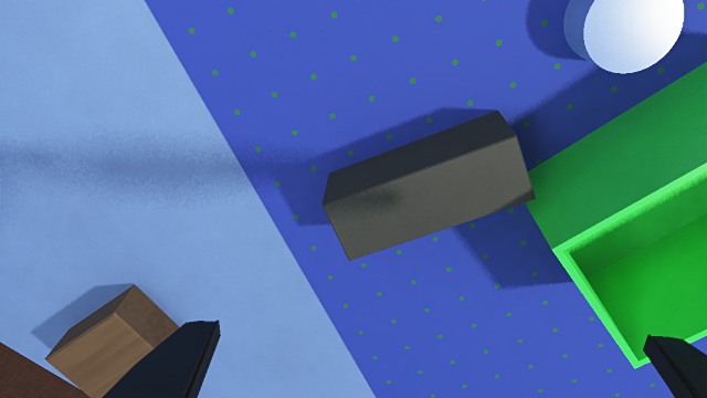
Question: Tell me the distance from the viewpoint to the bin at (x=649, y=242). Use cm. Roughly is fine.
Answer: 25cm

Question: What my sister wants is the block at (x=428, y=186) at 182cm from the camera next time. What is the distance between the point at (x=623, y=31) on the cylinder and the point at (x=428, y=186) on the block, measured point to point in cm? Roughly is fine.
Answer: 9cm

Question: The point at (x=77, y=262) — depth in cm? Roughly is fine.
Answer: 27cm

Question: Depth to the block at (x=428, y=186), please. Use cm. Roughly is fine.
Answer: 21cm

